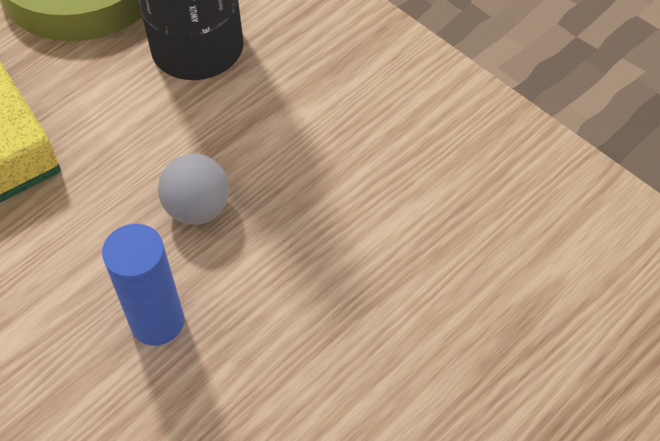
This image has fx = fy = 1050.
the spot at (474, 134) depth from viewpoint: 0.631 metres
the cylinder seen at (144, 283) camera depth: 0.504 metres
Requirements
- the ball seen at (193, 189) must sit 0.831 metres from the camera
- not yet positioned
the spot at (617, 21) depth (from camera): 1.823 metres
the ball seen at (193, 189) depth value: 0.569 metres
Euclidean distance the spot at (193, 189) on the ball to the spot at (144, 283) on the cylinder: 0.082 metres
